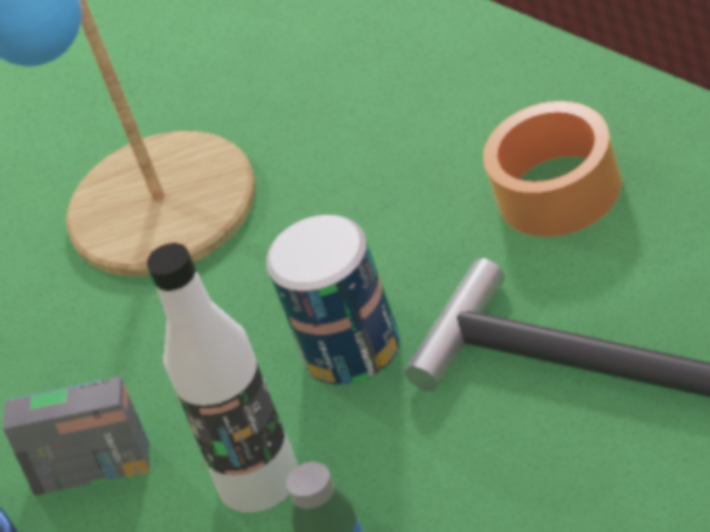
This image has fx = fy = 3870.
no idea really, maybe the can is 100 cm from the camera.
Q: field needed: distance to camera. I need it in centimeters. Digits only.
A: 278
